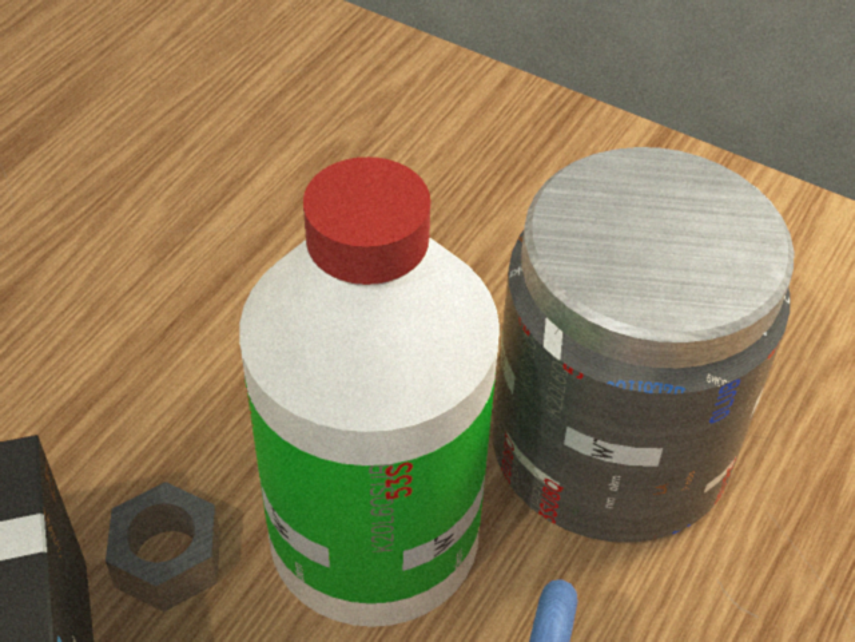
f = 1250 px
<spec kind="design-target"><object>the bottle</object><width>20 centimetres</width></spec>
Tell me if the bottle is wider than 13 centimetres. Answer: nope
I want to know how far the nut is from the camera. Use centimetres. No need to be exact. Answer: around 40 centimetres
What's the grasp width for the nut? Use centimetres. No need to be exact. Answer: around 4 centimetres
